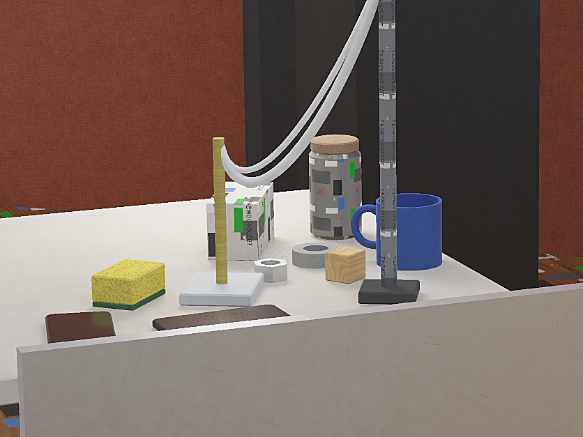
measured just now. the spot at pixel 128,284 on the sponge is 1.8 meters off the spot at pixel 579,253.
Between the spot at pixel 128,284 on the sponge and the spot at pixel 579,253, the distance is 1.8 meters.
